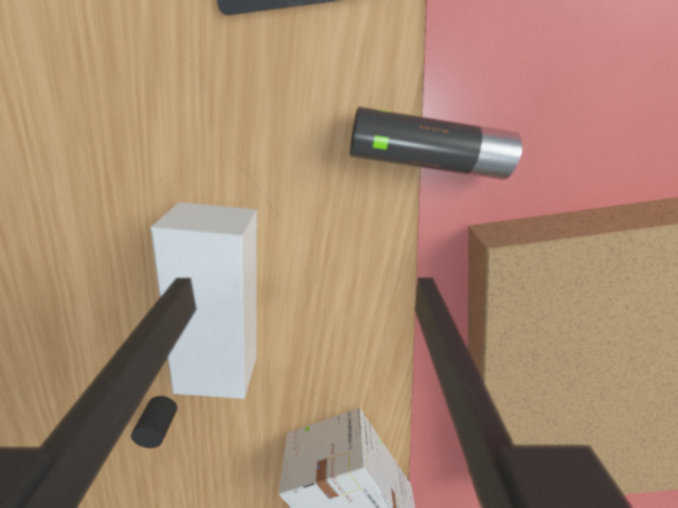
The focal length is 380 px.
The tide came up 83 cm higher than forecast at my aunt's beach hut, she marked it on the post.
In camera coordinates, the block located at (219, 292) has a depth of 17 cm.
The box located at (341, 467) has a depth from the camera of 22 cm.
